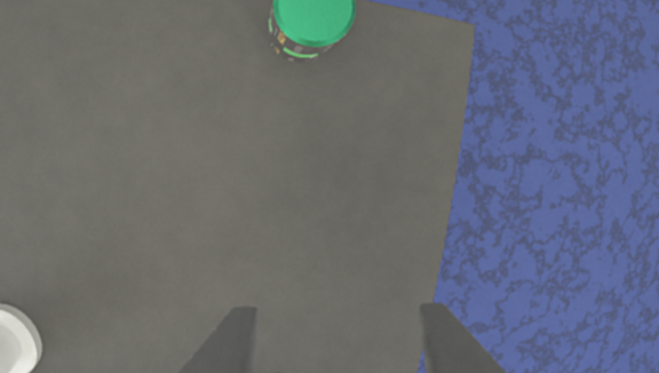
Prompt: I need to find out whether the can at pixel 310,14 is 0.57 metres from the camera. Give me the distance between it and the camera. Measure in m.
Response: 0.342 metres from the camera.

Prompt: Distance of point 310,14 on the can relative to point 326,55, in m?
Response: Roughly 0.127 metres in a straight line.

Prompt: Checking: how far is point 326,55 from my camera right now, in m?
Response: Somewhere near 0.468 metres.

